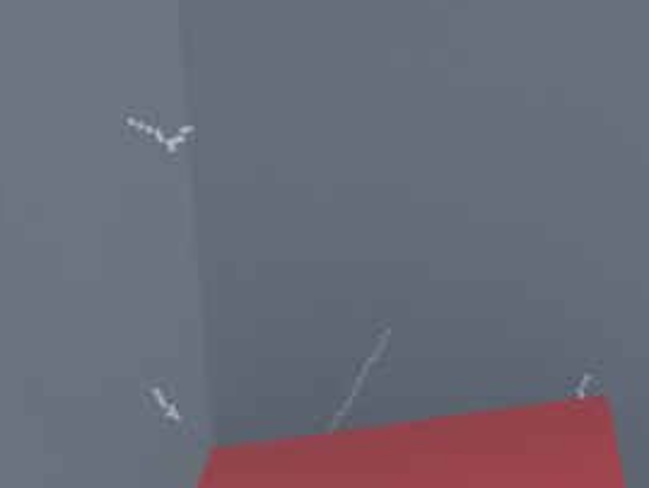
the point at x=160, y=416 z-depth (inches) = 5.5
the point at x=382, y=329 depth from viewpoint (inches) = 5.2
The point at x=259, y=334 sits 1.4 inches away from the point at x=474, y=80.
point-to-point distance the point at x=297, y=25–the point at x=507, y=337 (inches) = 1.5
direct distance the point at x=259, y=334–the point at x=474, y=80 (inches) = 1.4
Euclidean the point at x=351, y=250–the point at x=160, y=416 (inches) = 1.2
